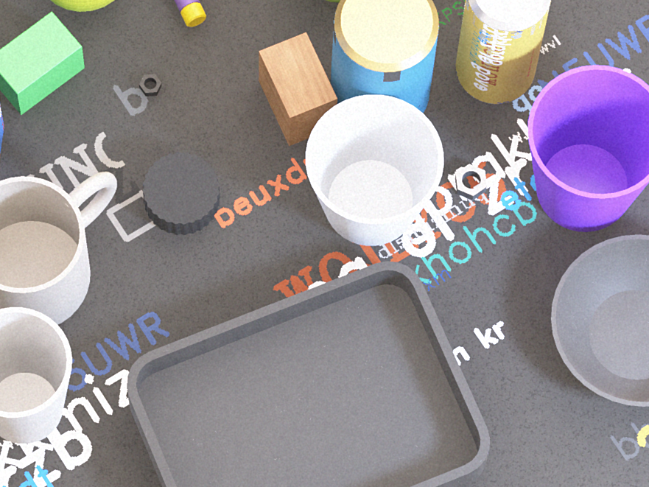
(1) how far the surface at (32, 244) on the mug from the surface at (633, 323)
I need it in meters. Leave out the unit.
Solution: 0.39
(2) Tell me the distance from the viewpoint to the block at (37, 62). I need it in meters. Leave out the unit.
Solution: 2.2
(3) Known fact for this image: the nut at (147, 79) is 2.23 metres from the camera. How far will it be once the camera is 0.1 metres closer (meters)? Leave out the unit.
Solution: 2.13
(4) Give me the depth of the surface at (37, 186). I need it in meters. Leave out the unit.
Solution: 2.13
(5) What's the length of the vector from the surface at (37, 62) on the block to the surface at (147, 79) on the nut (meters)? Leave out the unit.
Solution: 0.08
